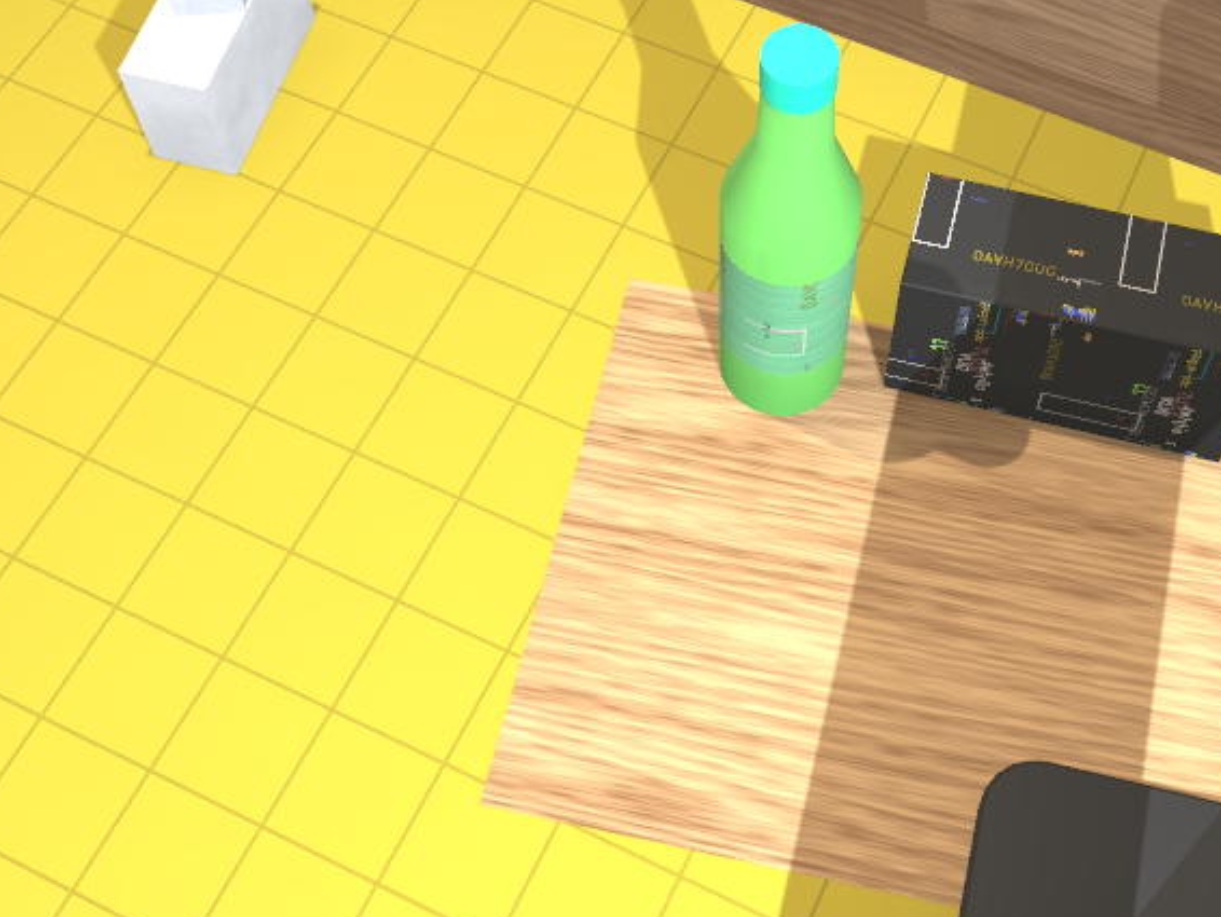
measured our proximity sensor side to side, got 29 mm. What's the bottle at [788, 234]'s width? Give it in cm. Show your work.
Depth ≈ 76.8 cm
Edges: (722, 216), (859, 223)
Span in pixels = √((859 − 722)² + (223 − 216)²) = 137 px
Focal length ≈ 1870 px
Actual span = depth × span in pixels ÷ focal length = 76.8 × 137 ÷ 1870 = 5.6 cm
